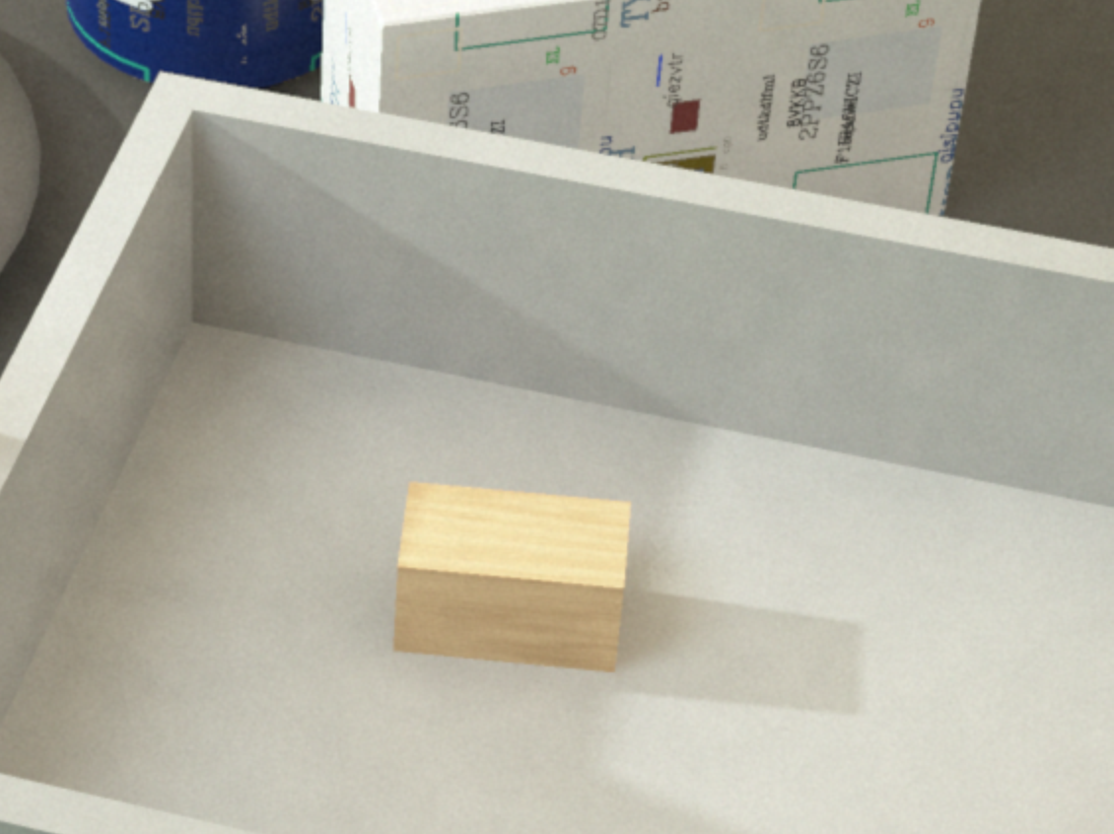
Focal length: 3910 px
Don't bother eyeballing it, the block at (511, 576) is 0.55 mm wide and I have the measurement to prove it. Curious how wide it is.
It looks closer to 53 mm, so I'd double-check that 0.55 mm.

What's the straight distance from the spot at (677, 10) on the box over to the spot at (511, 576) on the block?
About 174 mm

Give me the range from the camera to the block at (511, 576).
About 940 mm

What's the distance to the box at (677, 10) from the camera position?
About 1018 mm

